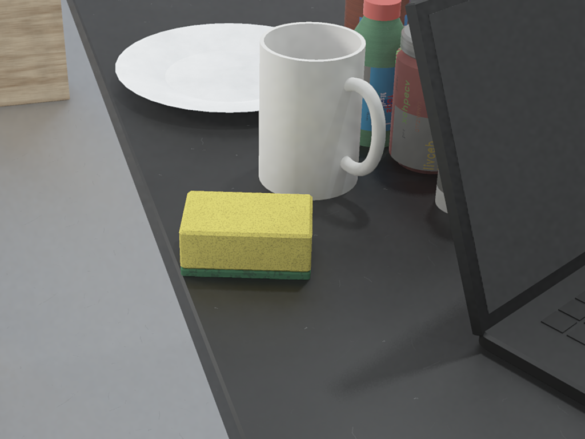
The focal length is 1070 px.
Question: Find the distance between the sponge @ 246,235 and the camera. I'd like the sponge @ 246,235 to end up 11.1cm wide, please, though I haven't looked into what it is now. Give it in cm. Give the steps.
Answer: True size ≈ 8.8 cm
Endpoints: (179, 233), (311, 237)
Size in the image = √((311 − 179)² + (237 − 233)²) = 132 px
Distance from the camera = focal length × true size / size in the image = 1070 × 8.8 / 132 = 71.3 cm
